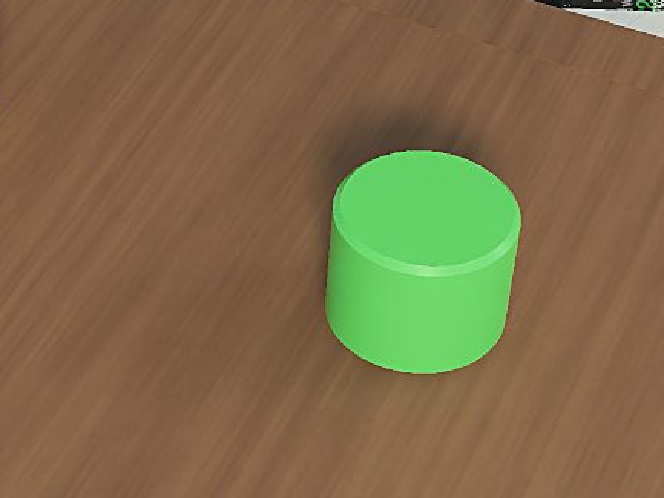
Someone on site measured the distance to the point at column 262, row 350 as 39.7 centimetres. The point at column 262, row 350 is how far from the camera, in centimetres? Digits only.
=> 39.7
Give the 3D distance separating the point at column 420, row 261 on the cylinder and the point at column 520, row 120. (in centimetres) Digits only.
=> 7.7
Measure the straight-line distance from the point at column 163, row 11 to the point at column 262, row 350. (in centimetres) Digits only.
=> 9.8
